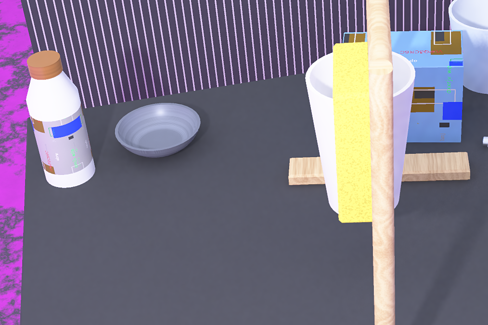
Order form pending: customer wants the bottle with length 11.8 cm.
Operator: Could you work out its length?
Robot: About 13.2 cm, I think.
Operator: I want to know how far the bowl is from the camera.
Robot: That's 106.2 cm.
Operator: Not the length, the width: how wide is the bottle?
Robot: I'd put it at 4.7 cm.
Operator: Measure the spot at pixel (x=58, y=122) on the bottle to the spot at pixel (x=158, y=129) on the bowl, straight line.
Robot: The distance is about 13 cm.
